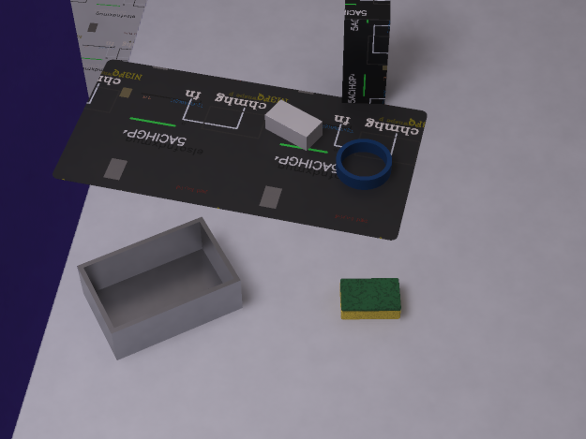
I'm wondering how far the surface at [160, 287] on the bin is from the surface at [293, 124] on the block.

0.4 m

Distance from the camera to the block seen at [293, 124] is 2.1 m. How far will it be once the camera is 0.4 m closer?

1.7 m

